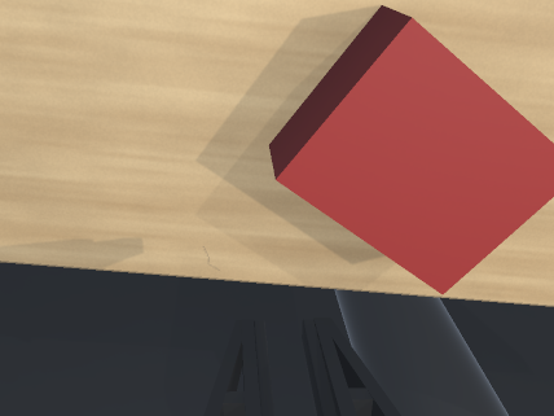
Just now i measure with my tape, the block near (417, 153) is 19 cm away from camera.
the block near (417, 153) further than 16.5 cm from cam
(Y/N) Y.
